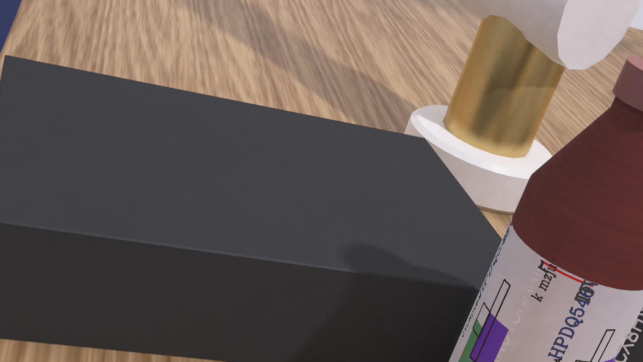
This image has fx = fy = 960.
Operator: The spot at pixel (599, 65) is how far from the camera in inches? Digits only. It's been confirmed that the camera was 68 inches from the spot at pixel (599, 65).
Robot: 68
